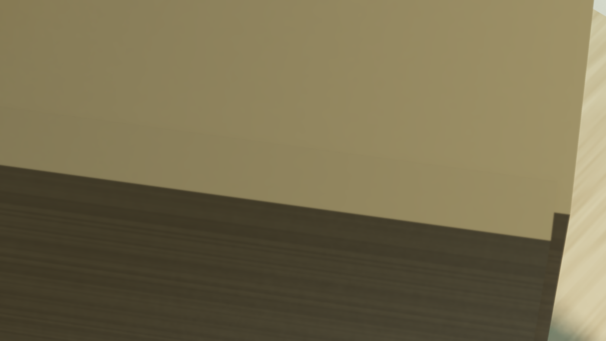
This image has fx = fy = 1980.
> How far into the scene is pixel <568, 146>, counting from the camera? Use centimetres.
43.5 centimetres
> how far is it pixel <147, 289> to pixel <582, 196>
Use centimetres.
67.7 centimetres
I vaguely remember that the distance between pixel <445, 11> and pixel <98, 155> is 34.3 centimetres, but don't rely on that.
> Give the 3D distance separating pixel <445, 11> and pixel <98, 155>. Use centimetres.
8.9 centimetres
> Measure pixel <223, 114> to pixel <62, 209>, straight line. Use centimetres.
4.2 centimetres
